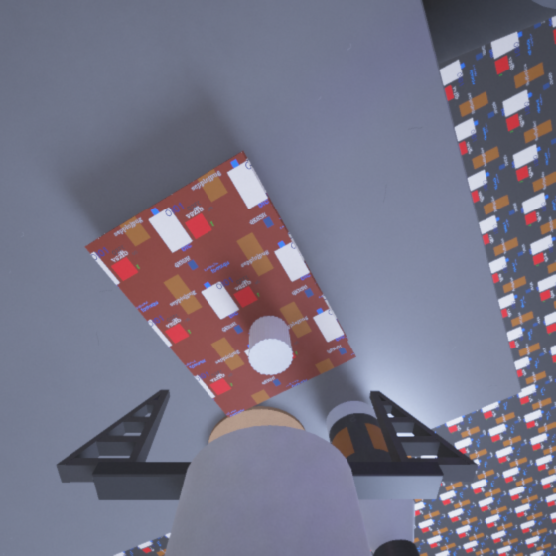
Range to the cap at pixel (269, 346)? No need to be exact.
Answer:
9 inches.
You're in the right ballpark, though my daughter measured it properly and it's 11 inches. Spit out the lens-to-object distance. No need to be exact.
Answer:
11 inches.
